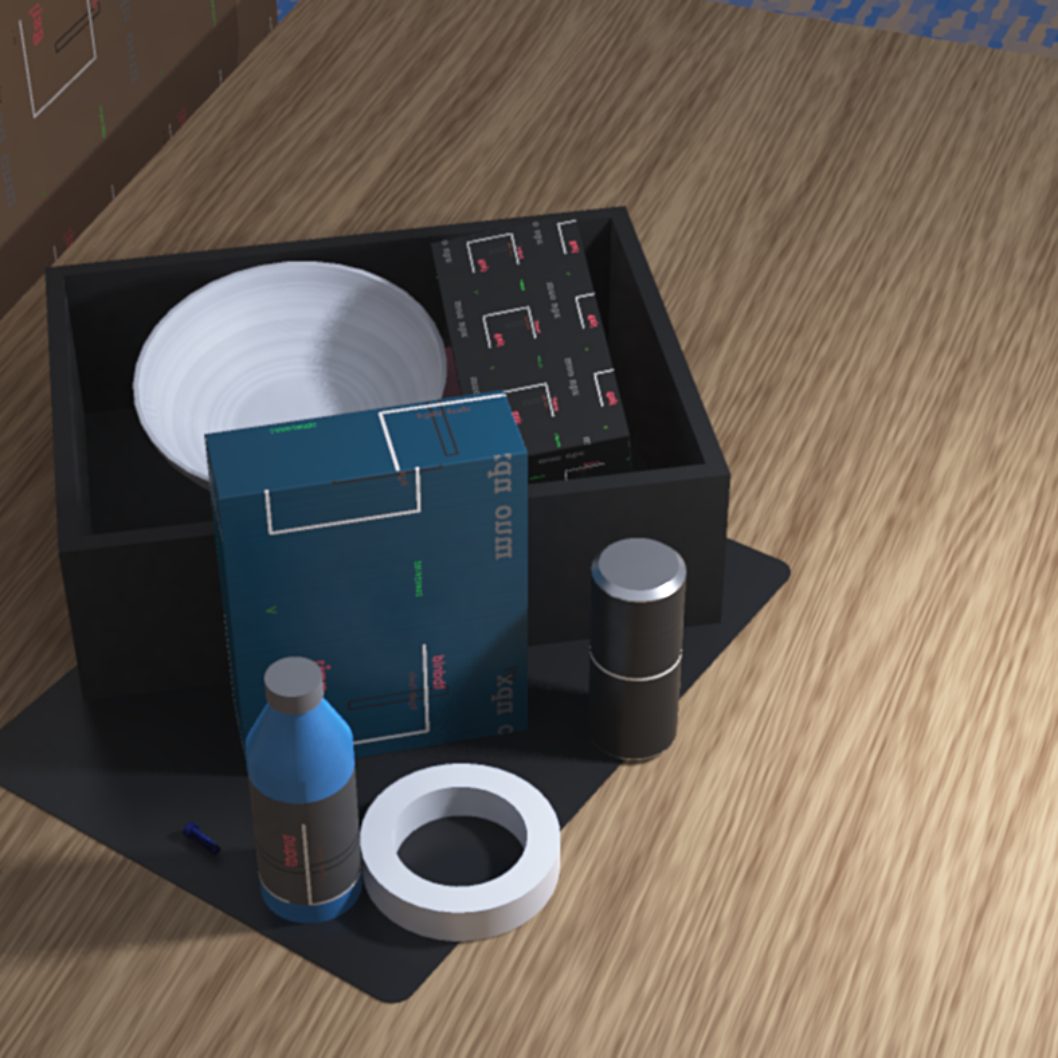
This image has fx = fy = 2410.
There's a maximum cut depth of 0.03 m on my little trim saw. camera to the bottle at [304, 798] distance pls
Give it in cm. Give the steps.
Physical span ~ 5.6 cm
Edge pixels: (250, 793), (354, 786)
Span in the image = sqrt((354 - 250)**2 + (793 - 786)**2) = 104 px
Distance from the camera = focal length * physical span / span in the image = 2410 * 5.6 / 104 = 129.8 cm
